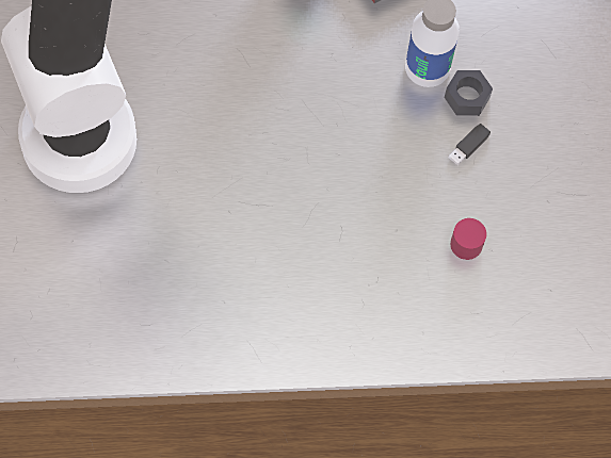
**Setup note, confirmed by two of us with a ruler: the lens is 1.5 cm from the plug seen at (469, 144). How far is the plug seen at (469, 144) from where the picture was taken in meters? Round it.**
1.5 cm can't be right. It looks like about 1.5 metres.

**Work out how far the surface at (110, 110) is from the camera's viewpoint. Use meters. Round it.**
about 1.4 metres

